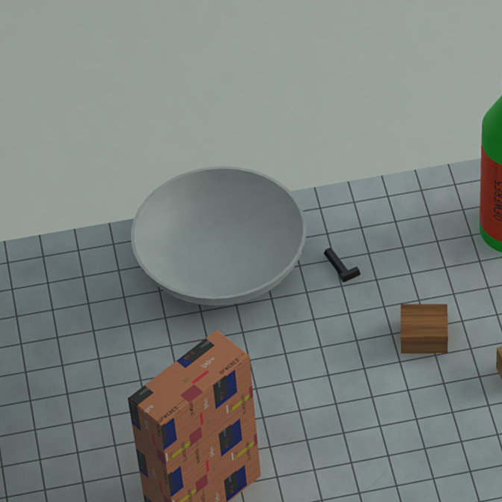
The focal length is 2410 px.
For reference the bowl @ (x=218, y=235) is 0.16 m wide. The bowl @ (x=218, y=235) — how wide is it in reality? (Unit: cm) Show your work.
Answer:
Real size = 16.0 cm (as stated)
No estimate is needed, so the answer is 16.0 cm.
